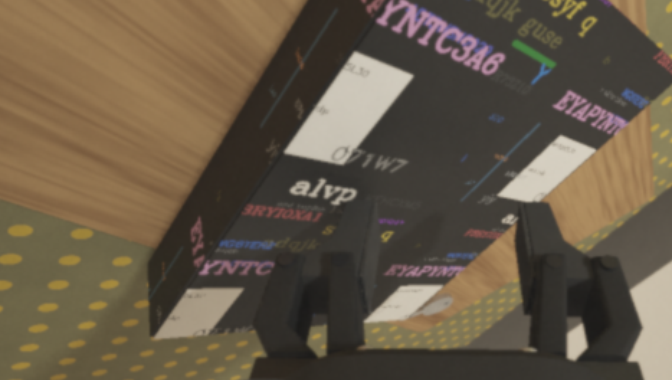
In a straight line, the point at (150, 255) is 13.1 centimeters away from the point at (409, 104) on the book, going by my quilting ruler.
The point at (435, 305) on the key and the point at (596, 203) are 13.5 centimeters apart.
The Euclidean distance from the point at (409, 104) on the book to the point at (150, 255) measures 13.1 centimeters.
